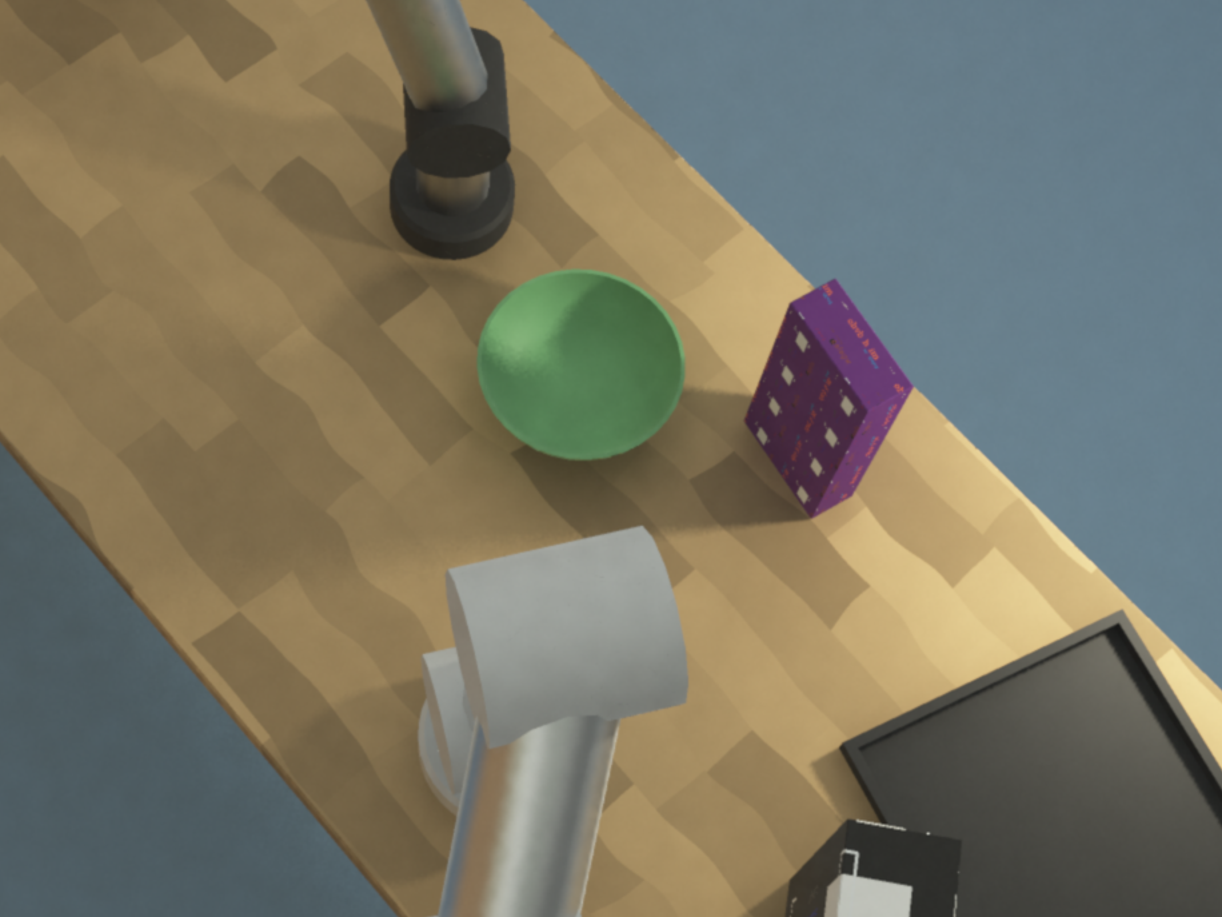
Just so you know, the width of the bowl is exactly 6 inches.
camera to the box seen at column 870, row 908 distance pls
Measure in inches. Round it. Roughly 47 inches
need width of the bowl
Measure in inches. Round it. 6 inches
